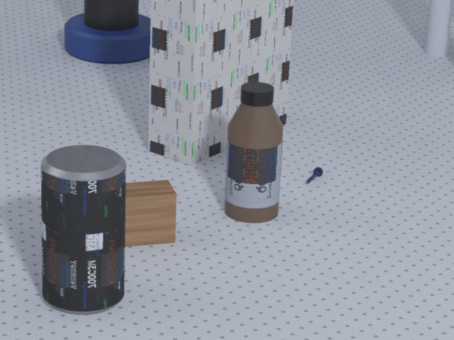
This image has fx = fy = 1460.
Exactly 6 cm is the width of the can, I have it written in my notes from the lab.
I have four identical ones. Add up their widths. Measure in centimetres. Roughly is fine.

That comes to 24 cm.

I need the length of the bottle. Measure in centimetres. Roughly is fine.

It's 12 cm long.

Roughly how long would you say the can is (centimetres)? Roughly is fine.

It's 12 cm long.

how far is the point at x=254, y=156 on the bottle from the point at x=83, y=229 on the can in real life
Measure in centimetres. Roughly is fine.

Straight line: 22 cm.

